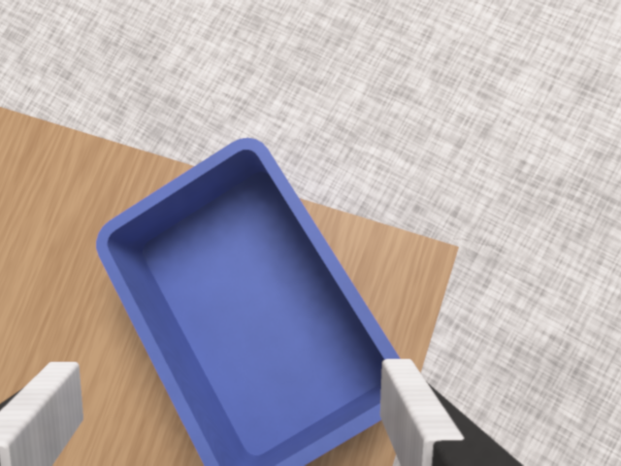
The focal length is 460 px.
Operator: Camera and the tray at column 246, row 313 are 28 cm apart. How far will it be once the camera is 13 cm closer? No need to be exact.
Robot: 15 cm
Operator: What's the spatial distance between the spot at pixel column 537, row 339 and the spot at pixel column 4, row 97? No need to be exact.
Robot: 39 cm
